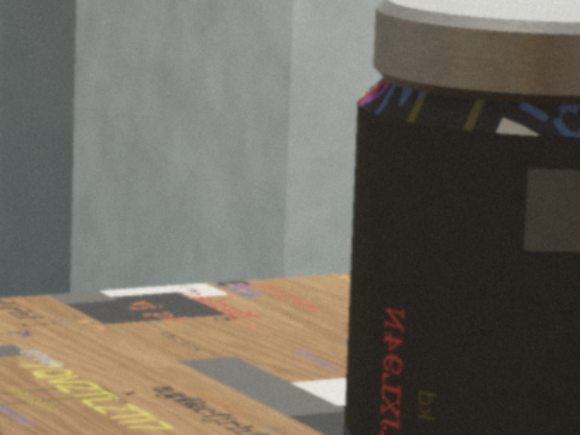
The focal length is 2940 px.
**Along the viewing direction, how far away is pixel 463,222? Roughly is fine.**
Roughly 53 cm.

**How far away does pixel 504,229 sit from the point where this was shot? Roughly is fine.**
Pixel 504,229 sits about 53 cm away.

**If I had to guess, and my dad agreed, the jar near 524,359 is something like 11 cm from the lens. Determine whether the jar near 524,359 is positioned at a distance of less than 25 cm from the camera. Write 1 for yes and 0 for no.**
0

